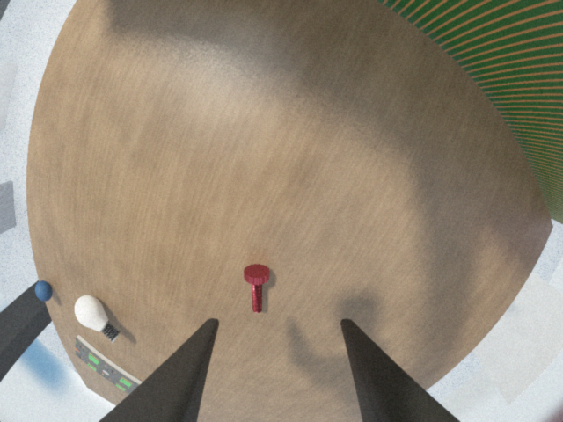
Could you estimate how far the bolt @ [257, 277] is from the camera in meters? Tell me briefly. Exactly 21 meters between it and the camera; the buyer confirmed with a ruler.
I think there's been a mix-up: it looks like 0.183 meters, not 21 meters.

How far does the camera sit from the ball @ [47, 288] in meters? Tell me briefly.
Estimated at 0.216 meters.

